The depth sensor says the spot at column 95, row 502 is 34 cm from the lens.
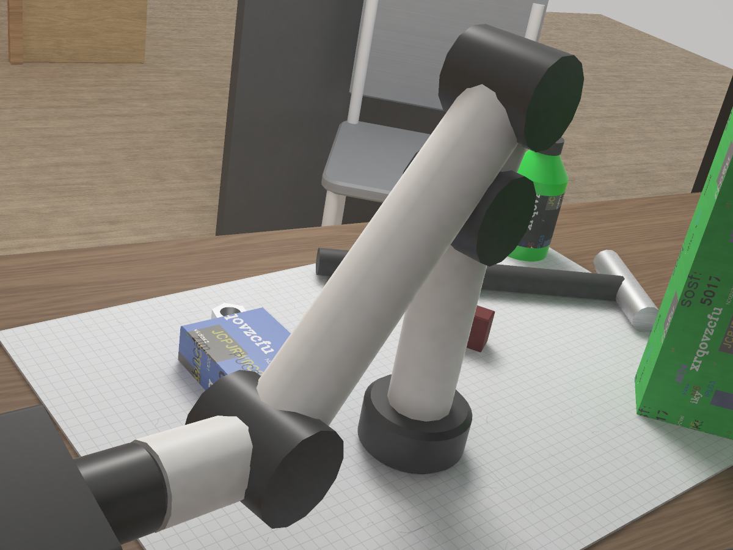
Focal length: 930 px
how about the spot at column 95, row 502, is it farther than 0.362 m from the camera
no

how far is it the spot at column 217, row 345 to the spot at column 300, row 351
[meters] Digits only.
0.175

